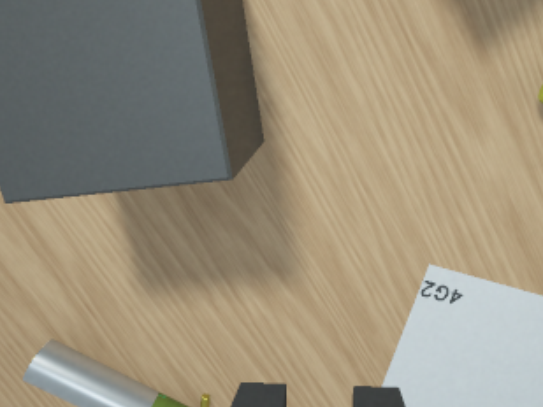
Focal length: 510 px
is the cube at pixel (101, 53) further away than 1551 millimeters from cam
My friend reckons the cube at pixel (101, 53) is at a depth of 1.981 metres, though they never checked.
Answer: no
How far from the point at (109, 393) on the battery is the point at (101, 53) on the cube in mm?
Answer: 139 millimeters
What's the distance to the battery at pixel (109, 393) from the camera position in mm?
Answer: 205 millimeters
